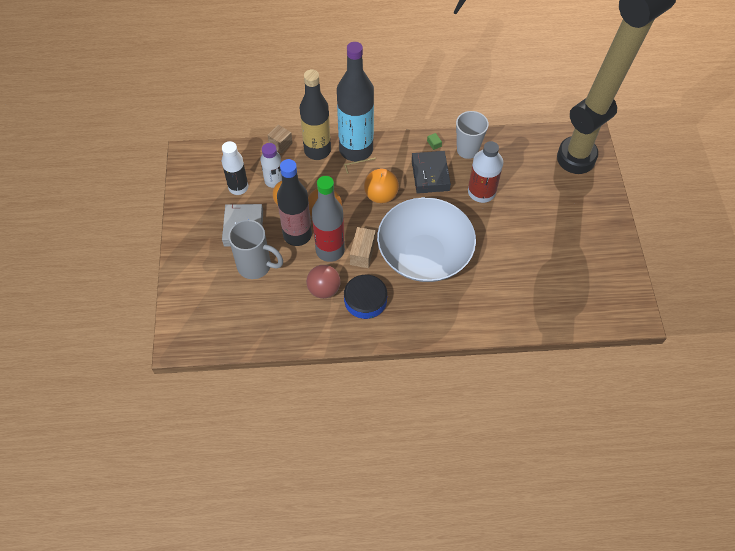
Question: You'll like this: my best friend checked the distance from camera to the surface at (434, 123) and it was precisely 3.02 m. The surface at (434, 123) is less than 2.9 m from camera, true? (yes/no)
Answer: No.

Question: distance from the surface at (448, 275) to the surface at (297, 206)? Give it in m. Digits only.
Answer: 0.36

